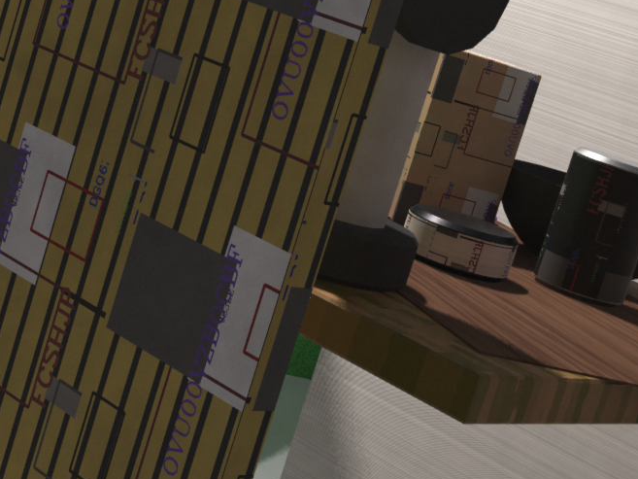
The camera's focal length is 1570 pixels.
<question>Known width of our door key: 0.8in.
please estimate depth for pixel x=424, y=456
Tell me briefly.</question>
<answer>Its depth is about 77.2in.</answer>
